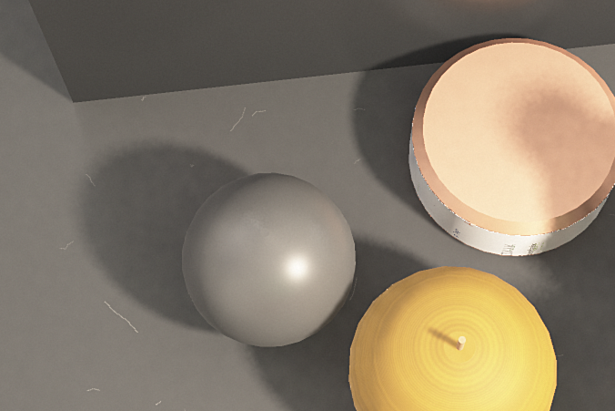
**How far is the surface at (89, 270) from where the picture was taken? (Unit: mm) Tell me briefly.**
574mm, roughly.

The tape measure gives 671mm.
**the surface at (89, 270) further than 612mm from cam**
Yes.

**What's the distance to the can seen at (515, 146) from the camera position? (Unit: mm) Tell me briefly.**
644mm.

